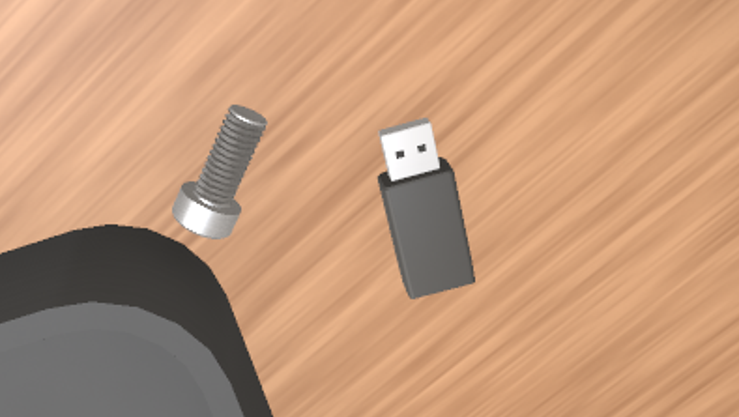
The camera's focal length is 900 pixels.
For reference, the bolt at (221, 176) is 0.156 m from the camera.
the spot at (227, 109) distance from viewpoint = 0.161 m
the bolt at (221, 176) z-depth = 0.156 m
